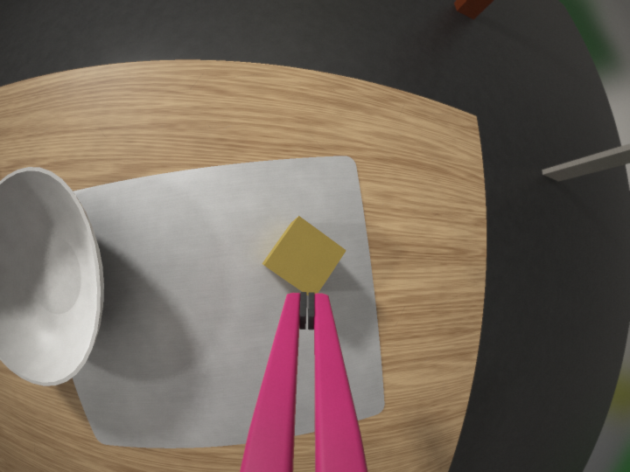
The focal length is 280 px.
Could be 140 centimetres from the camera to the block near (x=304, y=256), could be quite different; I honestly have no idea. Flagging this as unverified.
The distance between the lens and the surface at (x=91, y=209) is 19 centimetres.
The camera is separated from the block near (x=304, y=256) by 19 centimetres.
